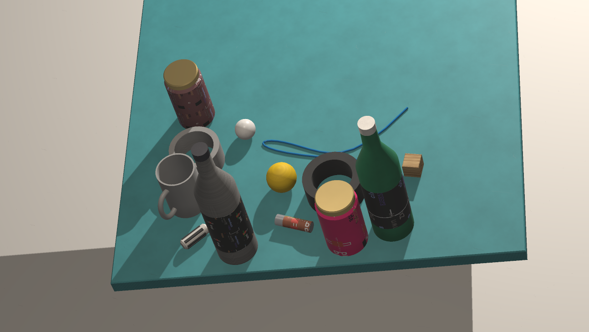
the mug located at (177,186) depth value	3.42 m
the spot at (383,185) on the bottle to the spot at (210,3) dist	0.75 m
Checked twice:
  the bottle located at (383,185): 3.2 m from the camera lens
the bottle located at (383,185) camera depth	3.2 m
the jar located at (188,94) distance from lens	3.48 m
